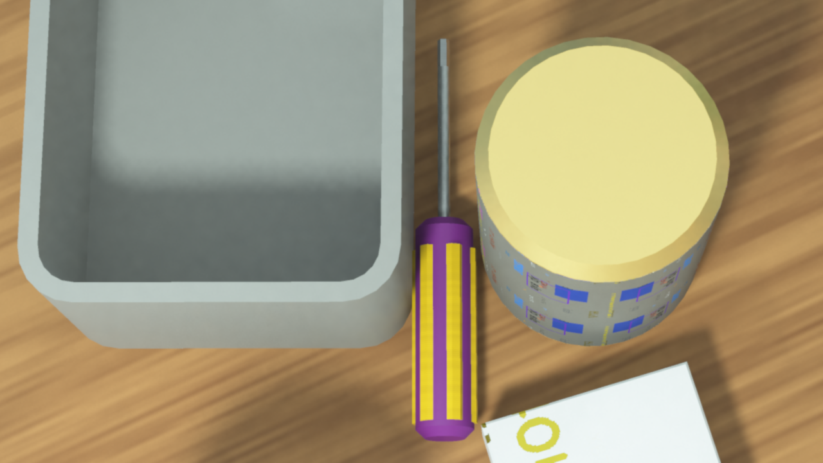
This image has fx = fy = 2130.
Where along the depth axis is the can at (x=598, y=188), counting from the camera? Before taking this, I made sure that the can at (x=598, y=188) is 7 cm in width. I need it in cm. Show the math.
Actual size ~ 7.0 cm (from the question)
Endpoints: (477, 198), (727, 184)
Size in the image = sqrt((727 - 477)**2 + (198 - 184)**2) = 250 px
Distance from the camera = focal length * actual size / size in the image = 2130 * 7.0 / 250 = 59.6 cm
